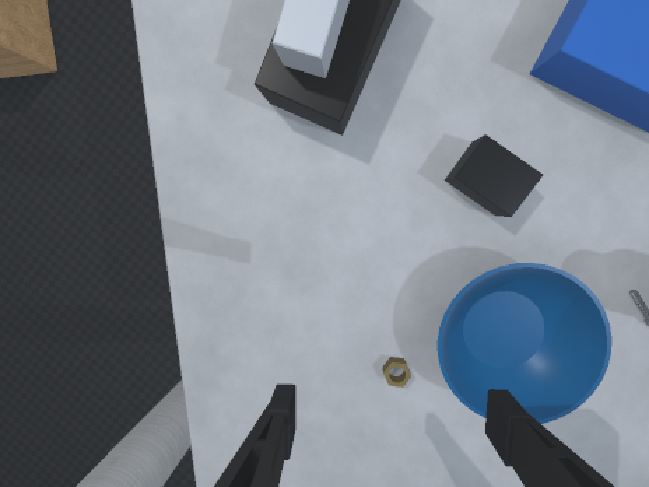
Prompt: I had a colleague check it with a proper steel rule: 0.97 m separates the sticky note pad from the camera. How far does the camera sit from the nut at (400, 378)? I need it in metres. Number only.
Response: 0.272

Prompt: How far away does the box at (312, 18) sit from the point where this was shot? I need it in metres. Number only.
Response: 0.183

